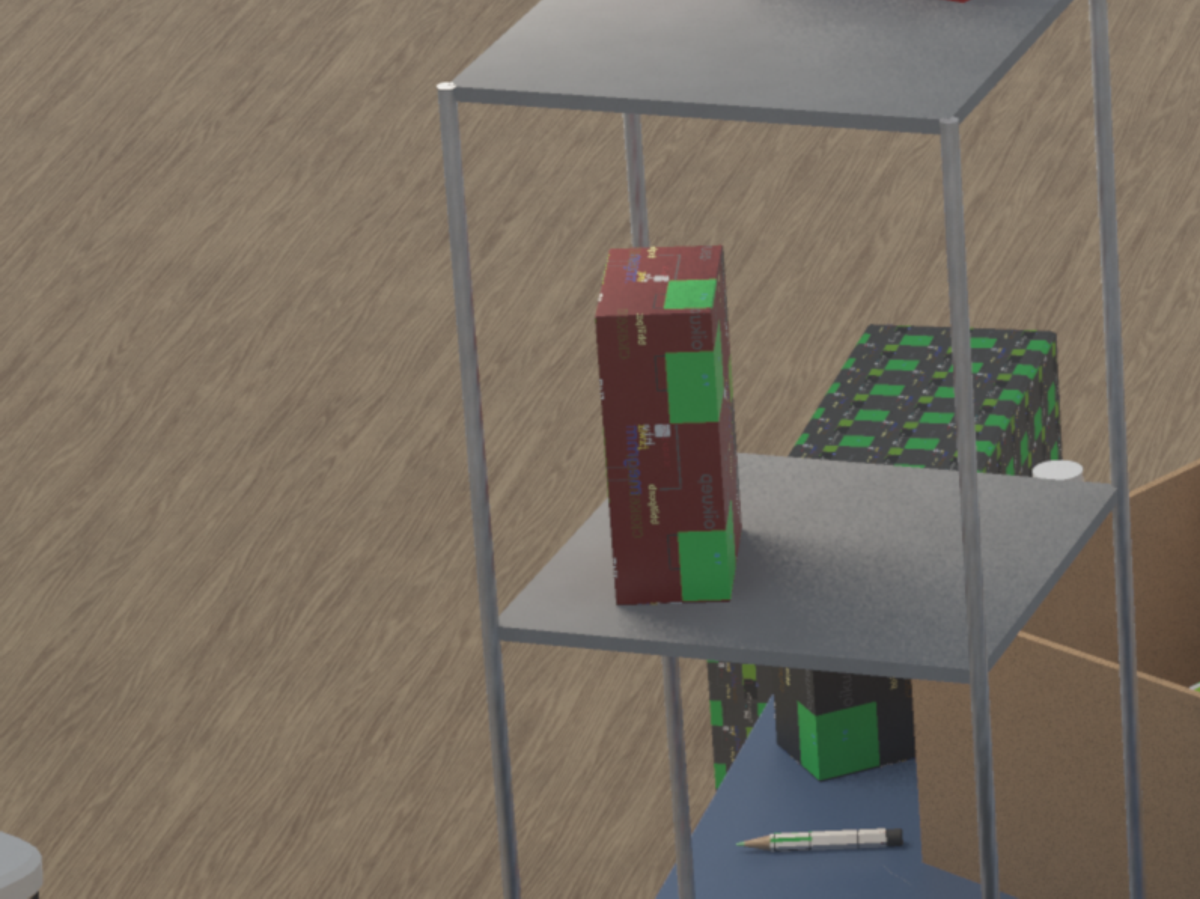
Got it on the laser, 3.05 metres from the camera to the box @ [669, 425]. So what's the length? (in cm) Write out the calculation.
Depth = 305.0 cm, as given
Opposite edges: (656, 247), (680, 603)
Size in pixels = sqrt((680 - 656)**2 + (603 - 247)**2) = 357 px
Focal length ~ 7220 px
Physical size = depth * size in pixels / focal length = 305.0 * 357 / 7220 = 15.1 cm
